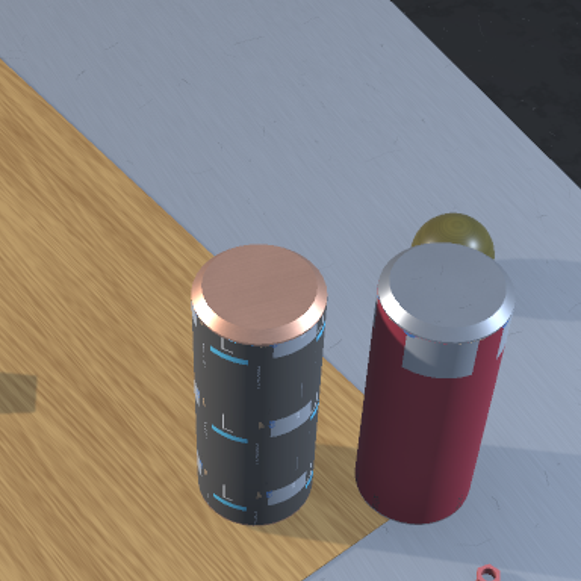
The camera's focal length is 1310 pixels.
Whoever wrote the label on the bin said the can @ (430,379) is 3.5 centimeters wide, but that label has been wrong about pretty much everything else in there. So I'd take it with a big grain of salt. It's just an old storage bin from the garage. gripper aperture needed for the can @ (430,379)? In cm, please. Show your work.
Depth ≈ 53.3 cm
Endpoints: (368, 368), (491, 398)
Size in pixels = √((491 − 368)² + (398 − 368)²) = 127 px
Real size = depth × size in pixels / focal length = 53.3 × 127 / 1310 = 5.2 cm
